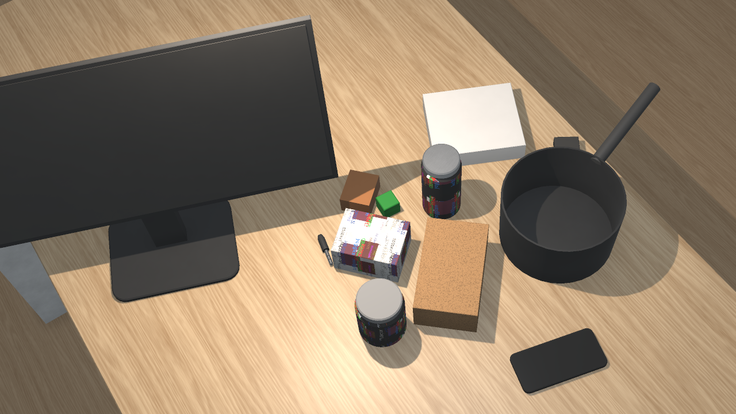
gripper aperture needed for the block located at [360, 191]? 0.2 feet
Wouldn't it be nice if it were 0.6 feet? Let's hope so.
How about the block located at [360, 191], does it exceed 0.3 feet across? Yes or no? no
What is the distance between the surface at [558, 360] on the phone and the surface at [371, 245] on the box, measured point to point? 1.2 feet
